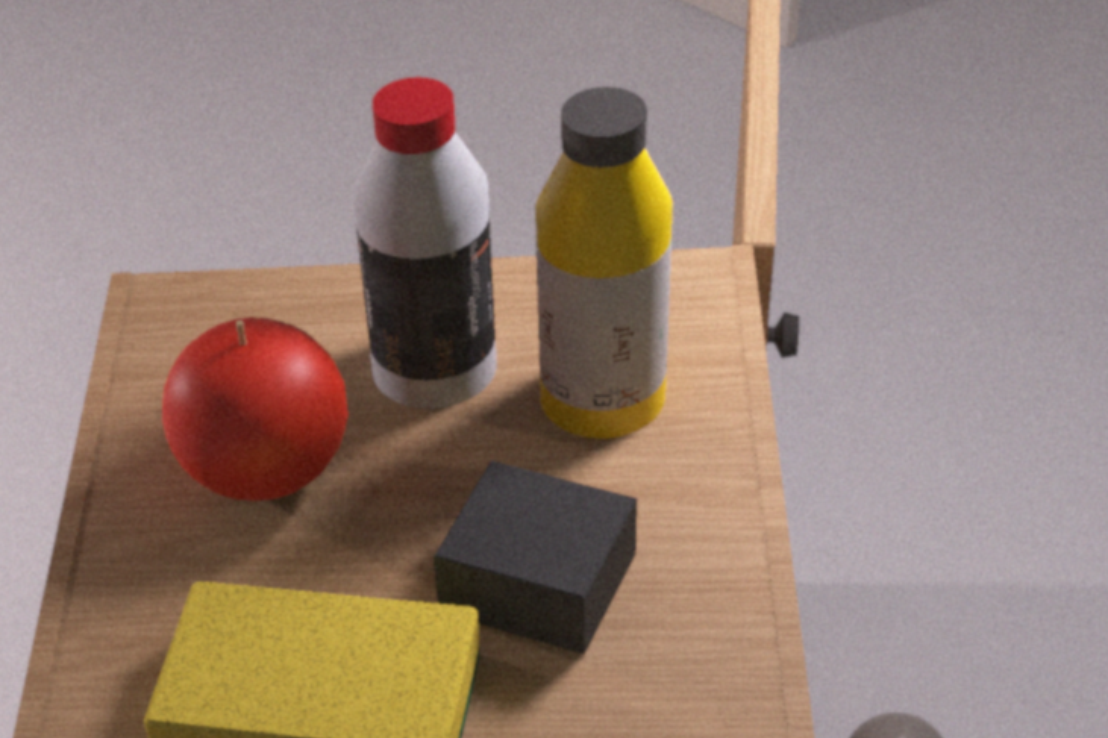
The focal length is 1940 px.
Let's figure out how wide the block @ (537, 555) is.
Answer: Approximately 6.3 cm.
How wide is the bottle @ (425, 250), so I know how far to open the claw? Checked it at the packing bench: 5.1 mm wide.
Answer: About 5.1 cm, going by the photo. Is 5.1 mm a typo?
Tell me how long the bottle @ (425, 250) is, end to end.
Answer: Estimated 13.3 cm.
